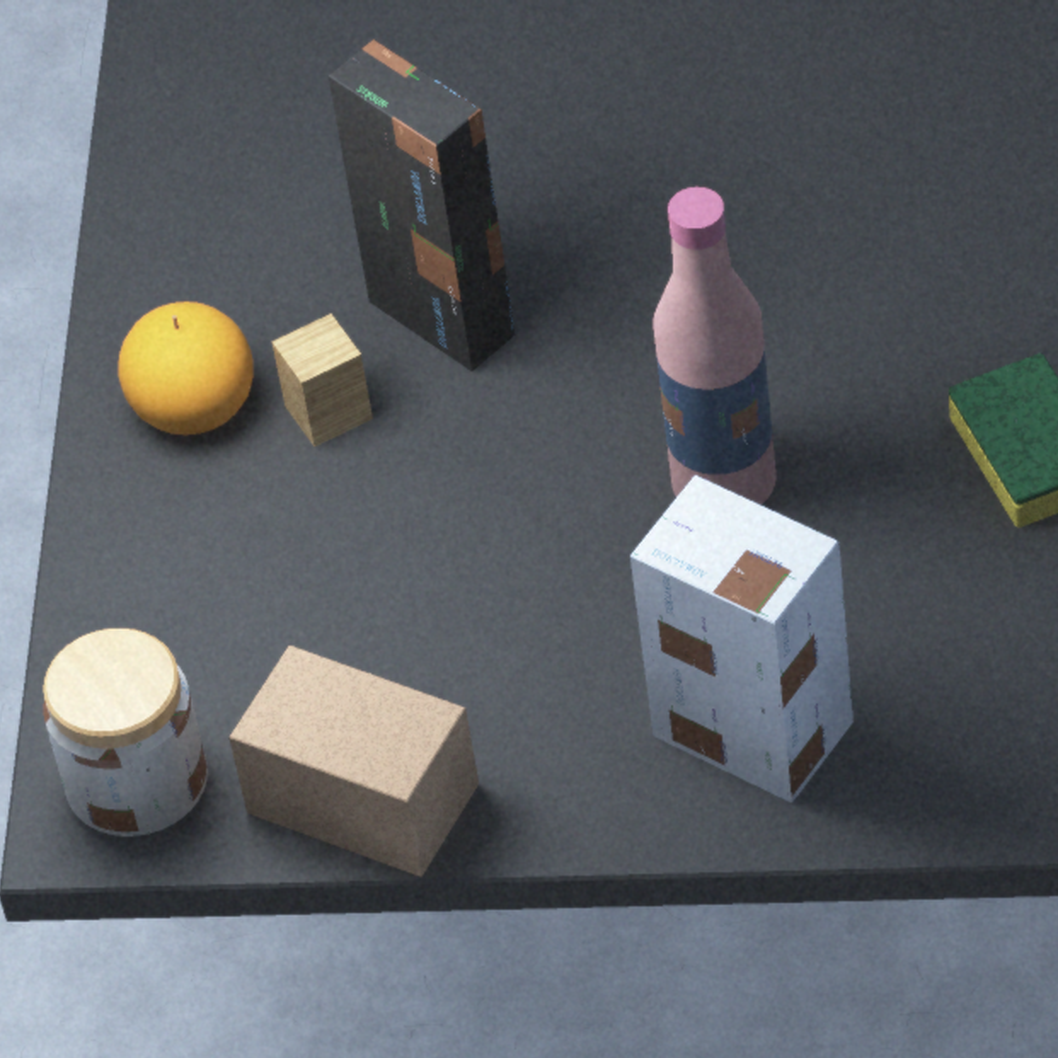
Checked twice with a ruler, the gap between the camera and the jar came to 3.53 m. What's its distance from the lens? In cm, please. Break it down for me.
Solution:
Distance ≈ 353.0 cm (as stated)
Answer: 353.0 cm
